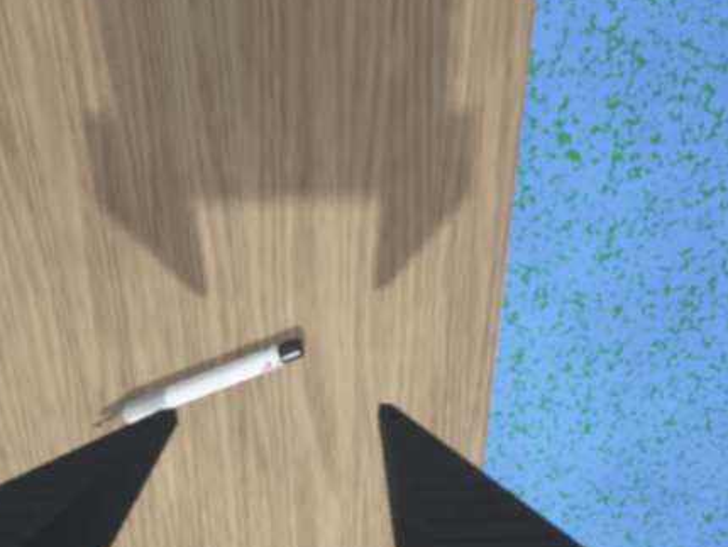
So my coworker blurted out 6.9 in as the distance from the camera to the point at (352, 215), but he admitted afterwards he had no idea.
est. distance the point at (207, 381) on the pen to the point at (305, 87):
4.6 in
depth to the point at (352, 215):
5.2 in
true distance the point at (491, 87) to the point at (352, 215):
2.7 in
